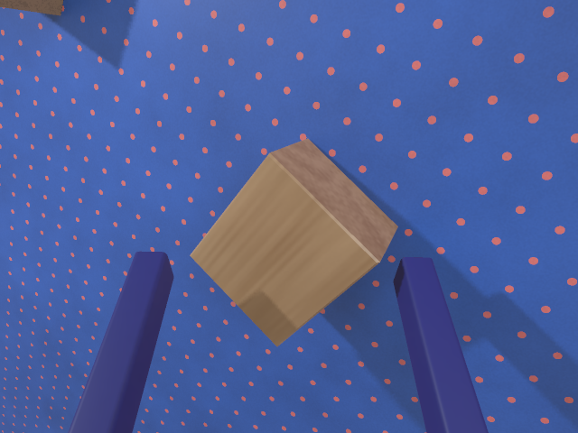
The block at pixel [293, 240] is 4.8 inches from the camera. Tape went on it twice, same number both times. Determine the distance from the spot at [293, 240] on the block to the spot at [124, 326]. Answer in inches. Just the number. 2.1
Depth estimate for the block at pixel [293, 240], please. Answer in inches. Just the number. 4.8
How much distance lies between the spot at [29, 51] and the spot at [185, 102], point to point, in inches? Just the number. 3.6
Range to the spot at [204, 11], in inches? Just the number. 5.7
